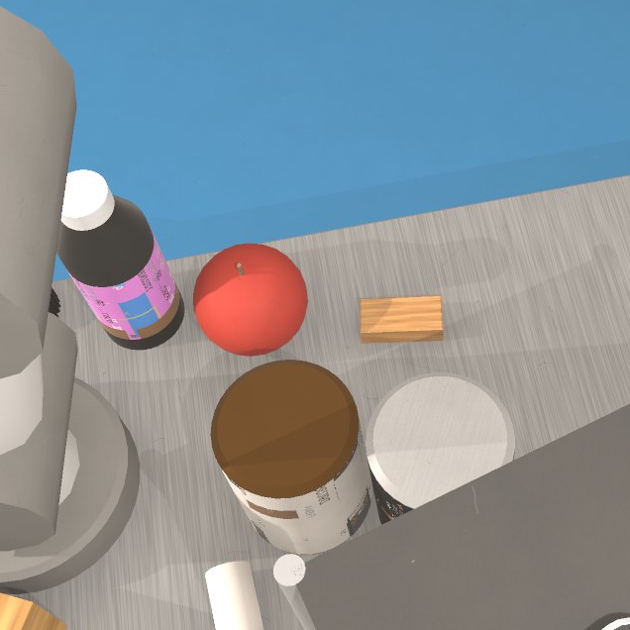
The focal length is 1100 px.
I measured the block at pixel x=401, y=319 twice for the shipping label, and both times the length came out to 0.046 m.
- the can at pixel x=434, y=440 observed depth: 0.484 m
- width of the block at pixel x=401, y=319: 0.024 m
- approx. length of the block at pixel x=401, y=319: 0.046 m
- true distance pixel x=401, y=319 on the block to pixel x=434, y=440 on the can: 0.135 m
